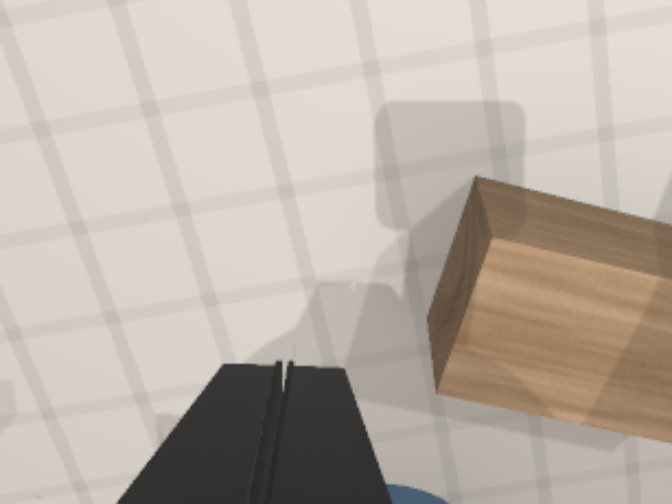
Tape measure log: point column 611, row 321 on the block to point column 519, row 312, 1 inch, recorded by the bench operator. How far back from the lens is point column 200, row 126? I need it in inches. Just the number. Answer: 10.6
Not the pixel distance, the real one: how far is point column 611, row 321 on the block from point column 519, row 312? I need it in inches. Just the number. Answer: 1
